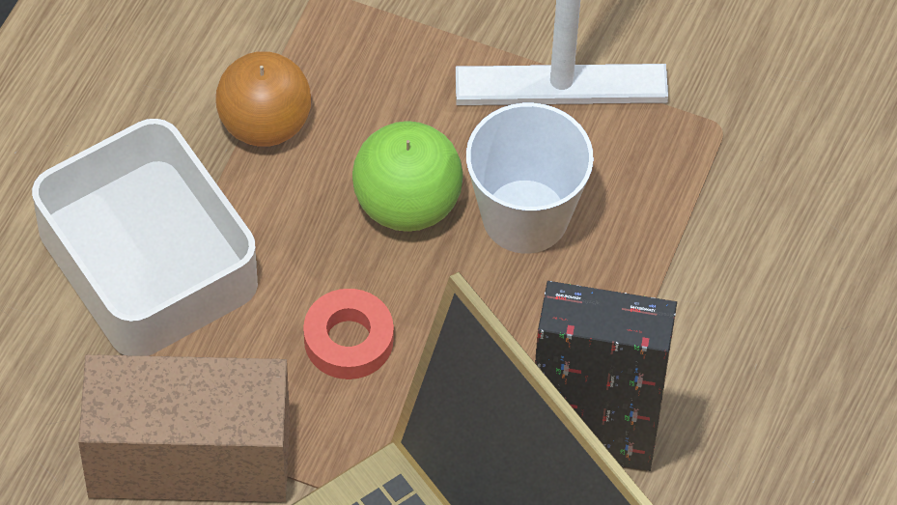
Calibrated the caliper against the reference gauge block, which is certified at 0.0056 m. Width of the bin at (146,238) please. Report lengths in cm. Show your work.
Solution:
Distance: about 243.0 cm
Edges: (73, 286), (218, 187)
Apparent span = sqrt((218 - 73)^2 + (286 - 187)^2) = 176 px
Focal length: about 3340 px
Actual span = distance * apparent span / focal length = 243.0 * 176 / 3340 = 12.8 cm
